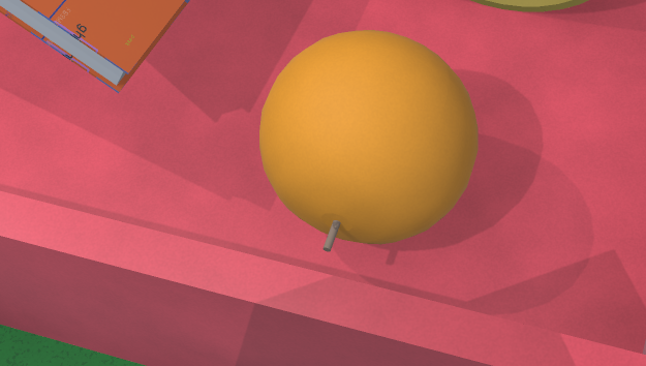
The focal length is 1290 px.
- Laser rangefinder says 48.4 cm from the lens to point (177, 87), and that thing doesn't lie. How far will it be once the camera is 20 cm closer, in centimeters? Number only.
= 28.4
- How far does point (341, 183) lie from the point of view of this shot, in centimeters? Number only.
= 39.1
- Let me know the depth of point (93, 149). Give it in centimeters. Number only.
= 47.3
